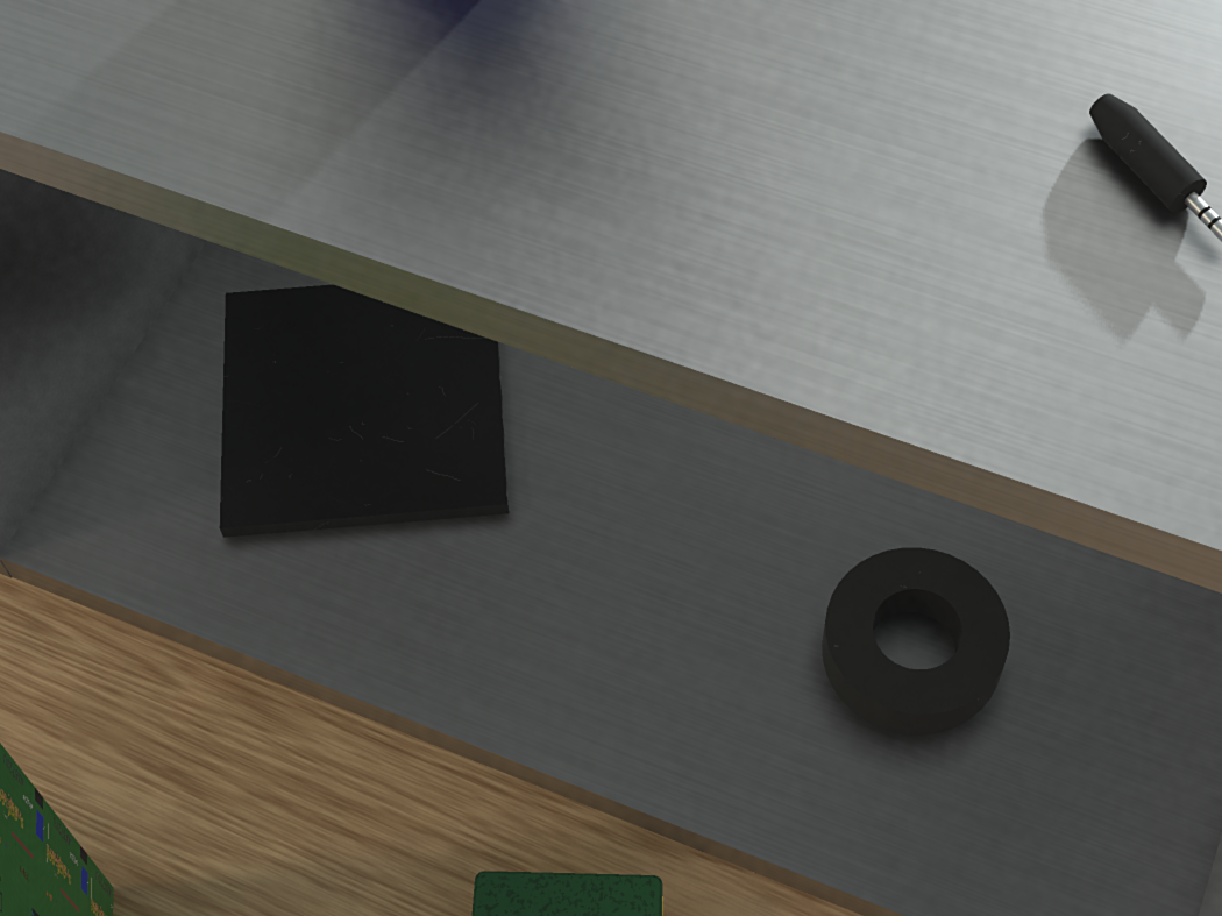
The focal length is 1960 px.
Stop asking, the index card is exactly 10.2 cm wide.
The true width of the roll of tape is 6.5 cm.
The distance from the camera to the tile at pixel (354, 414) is 76.7 cm.
